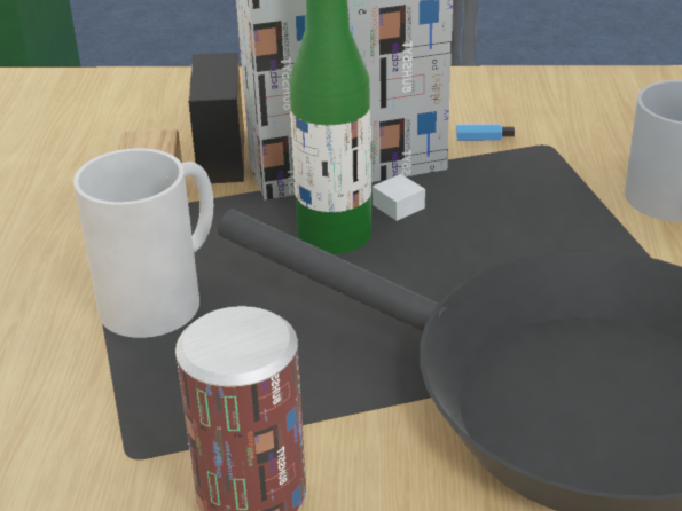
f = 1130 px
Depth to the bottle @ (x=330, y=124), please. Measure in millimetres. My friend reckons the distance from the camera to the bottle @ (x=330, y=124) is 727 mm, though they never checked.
823 mm
